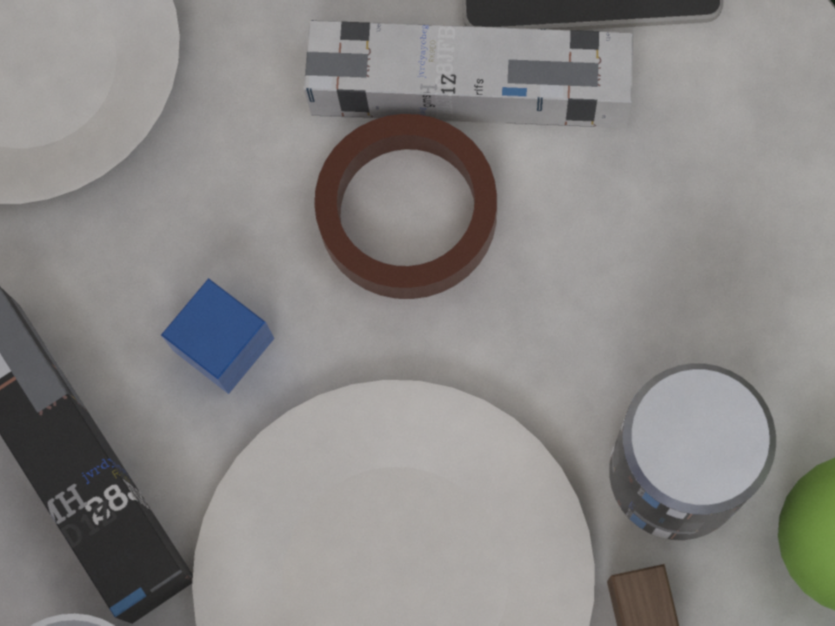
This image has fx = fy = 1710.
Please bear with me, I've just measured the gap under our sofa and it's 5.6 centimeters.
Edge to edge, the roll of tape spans 10 centimeters.
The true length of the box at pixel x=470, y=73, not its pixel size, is 18 centimeters.
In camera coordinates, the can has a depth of 82 centimeters.
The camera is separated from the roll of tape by 95.9 centimeters.
